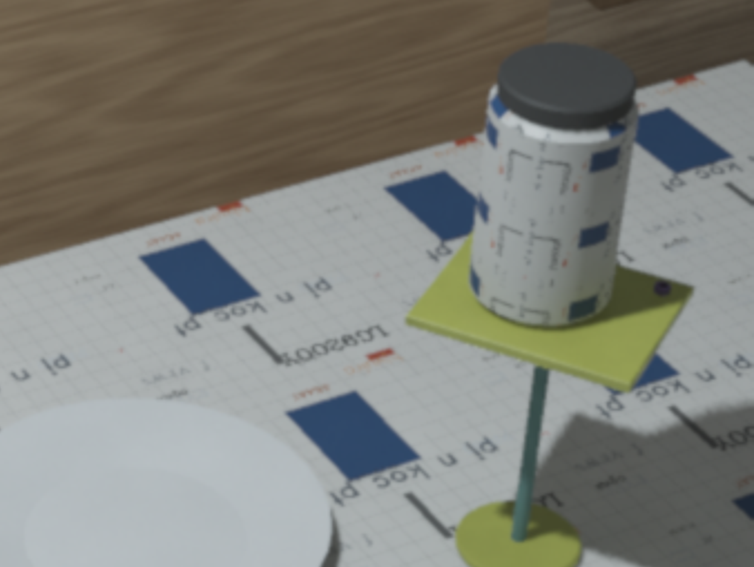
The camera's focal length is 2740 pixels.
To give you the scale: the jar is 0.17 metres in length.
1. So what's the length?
0.17 metres.
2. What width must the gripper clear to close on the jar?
0.09 metres.
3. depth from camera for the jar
1.6 metres.
